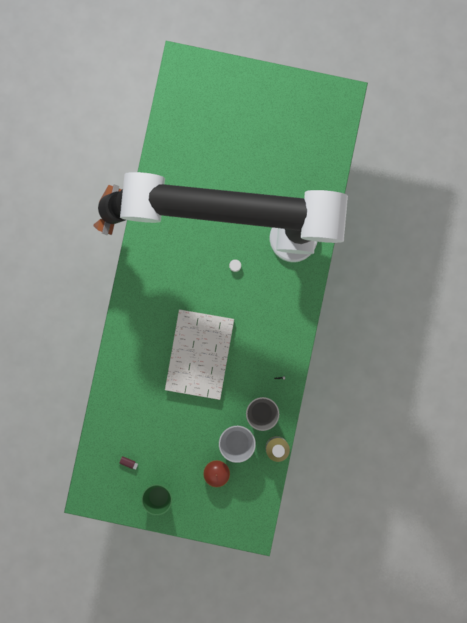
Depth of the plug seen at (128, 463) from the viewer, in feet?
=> Approximately 10.3ft
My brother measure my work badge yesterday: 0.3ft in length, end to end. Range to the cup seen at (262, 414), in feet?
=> Approximately 10.3ft
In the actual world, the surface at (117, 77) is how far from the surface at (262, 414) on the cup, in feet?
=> Approximately 4.3ft
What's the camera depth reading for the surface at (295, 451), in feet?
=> Approximately 12.5ft
